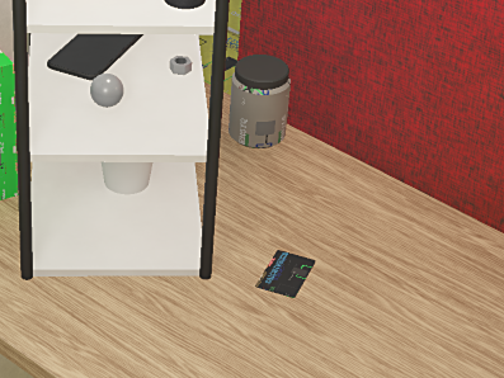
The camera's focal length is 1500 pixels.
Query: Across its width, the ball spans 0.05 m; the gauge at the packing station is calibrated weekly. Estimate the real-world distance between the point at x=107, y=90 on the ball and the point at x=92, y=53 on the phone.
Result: It comes to 0.16 m.
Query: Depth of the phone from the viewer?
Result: The camera is 2.41 m from the phone.
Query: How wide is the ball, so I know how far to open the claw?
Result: According to the information above, 0.05 m.
